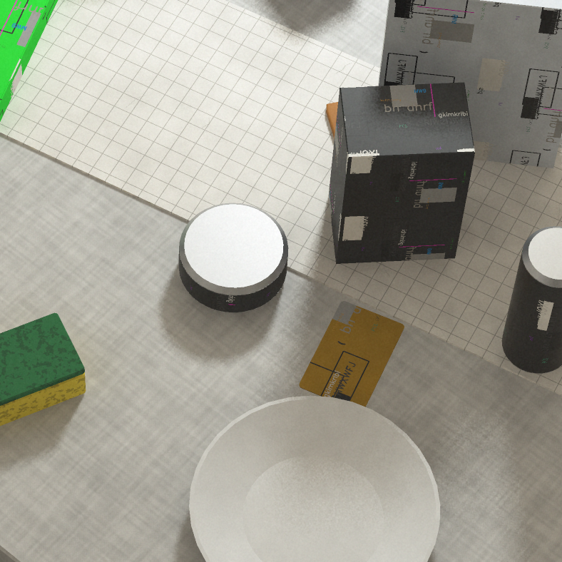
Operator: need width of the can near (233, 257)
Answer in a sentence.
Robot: That'd be about 0.08 metres.
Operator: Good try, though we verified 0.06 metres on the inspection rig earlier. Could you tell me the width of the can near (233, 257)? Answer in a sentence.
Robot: That's given as 0.06 metres.
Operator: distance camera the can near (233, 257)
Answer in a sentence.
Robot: The depth is 1.36 metres.
